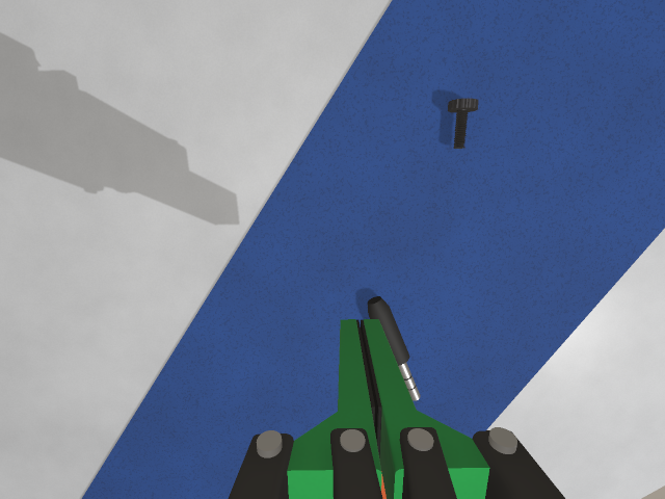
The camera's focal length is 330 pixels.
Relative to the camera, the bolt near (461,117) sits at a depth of 6.5 inches.
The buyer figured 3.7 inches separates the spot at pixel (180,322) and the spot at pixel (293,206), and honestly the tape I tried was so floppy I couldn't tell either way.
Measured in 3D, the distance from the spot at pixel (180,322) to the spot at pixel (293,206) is 3.9 inches.
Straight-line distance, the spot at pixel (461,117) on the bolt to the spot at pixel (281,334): 6.2 inches.
